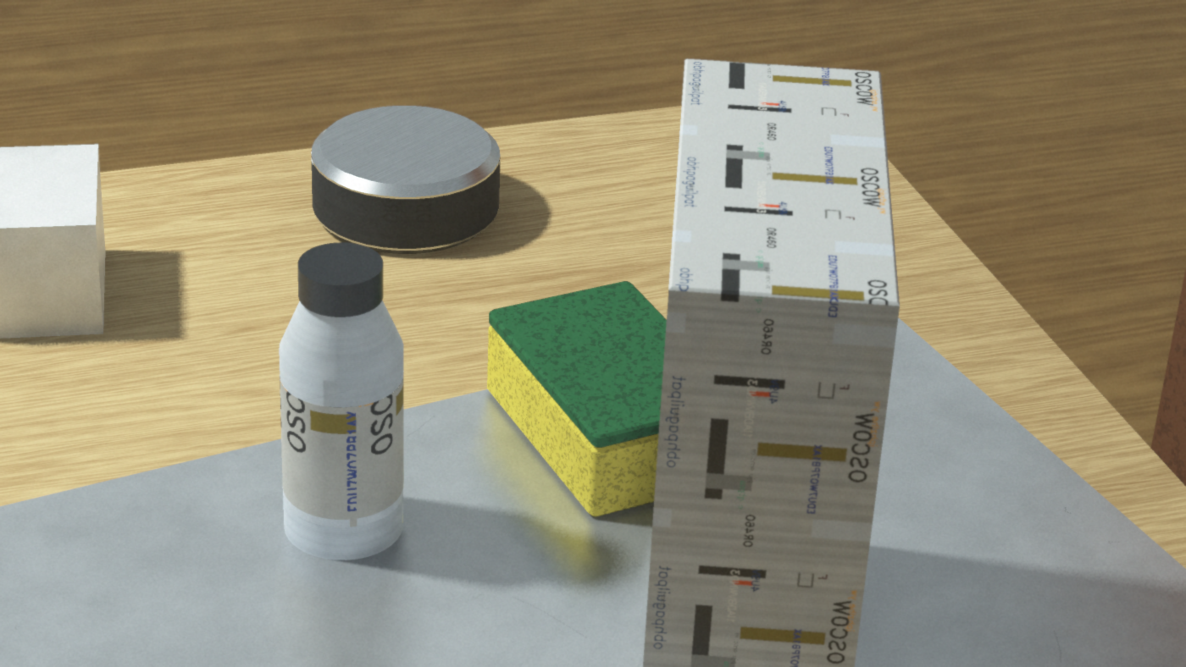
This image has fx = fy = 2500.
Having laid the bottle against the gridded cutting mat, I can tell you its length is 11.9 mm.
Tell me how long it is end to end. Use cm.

About 11.9 cm, going by the photo. Is 11.9 mm a typo?

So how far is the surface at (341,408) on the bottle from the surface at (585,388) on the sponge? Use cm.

11.1 cm

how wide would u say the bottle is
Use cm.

4.4 cm

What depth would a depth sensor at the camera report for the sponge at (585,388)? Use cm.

95.3 cm

